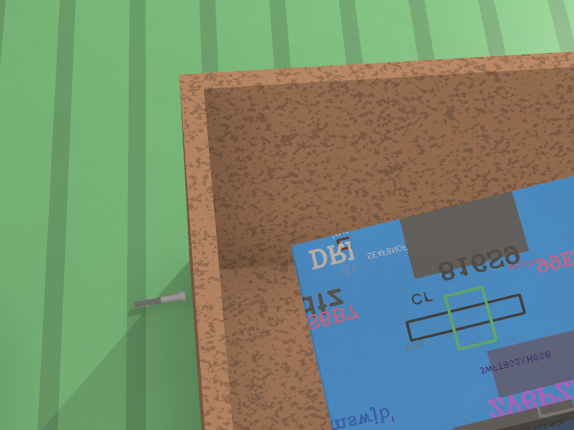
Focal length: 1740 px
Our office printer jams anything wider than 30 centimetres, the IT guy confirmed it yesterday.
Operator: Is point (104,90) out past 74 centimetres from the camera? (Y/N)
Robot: Y
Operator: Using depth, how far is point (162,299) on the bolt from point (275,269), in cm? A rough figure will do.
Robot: 6 centimetres
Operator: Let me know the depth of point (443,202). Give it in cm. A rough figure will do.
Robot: 81 centimetres
